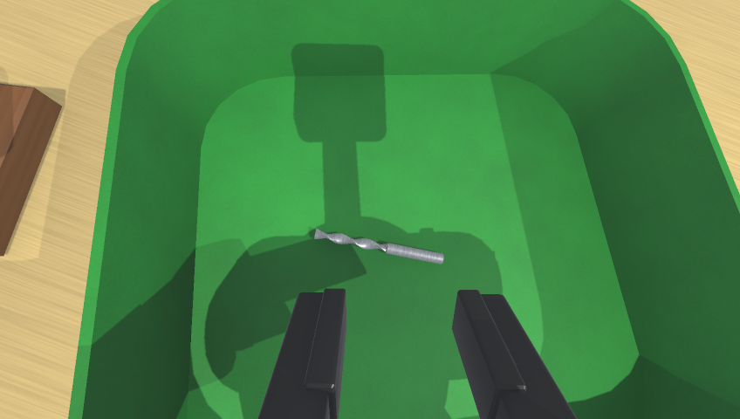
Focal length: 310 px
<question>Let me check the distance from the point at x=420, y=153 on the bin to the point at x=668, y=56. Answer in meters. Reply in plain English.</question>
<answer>The straight-line distance between the point at x=420, y=153 on the bin and the point at x=668, y=56 is 0.101 m.</answer>
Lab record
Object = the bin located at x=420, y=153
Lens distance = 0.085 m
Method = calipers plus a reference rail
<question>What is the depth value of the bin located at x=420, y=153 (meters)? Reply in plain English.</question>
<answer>The bin located at x=420, y=153 sits 0.085 m from the camera.</answer>
